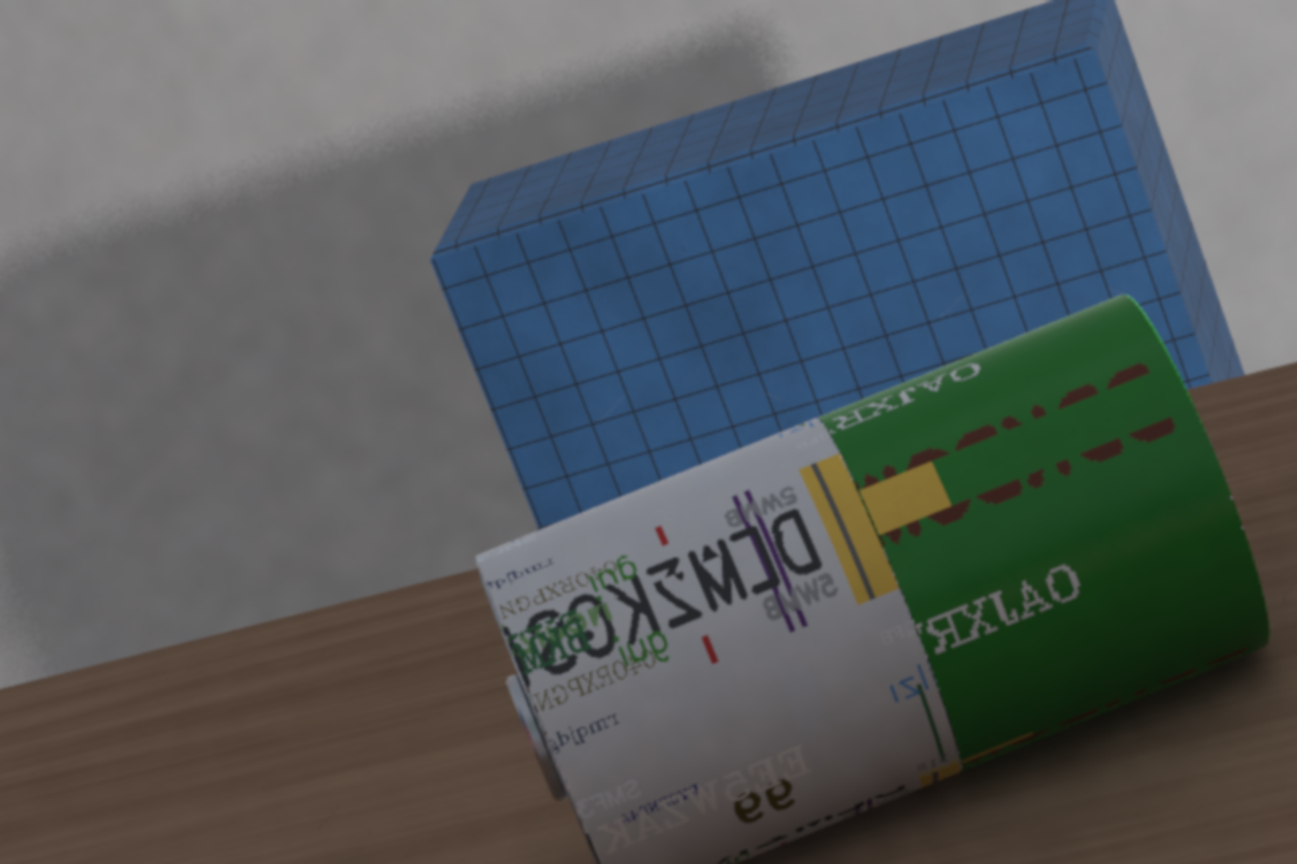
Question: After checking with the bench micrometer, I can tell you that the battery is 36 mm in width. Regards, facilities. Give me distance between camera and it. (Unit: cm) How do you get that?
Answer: Real size ≈ 3.6 cm (from the question)
Edge pixels: (801, 424), (945, 777)
Apparent size = sqrt((945 - 801)^2 + (777 - 424)^2) = 381 px
Focal length ≈ 5250 px
Distance = focal length * real size / apparent size = 5250 * 3.6 / 381 = 49.6 cm
